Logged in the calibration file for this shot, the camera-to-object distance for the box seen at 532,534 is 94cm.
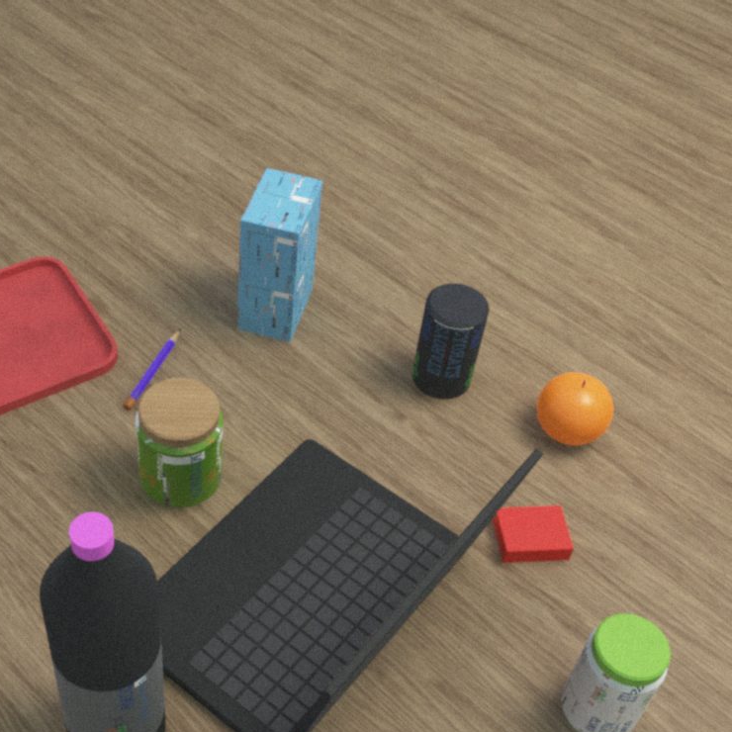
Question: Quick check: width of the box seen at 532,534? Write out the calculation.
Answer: Depth = 94.0 cm (from the question)
Edges: (495, 535), (567, 532)
Span in pixels = sqrt((567 - 495)**2 + (535 - 532)**2) = 72 px
Focal length ~ 1180 px
Actual span = depth * span in pixels / focal length = 94.0 * 72 / 1180 = 5.7 cm
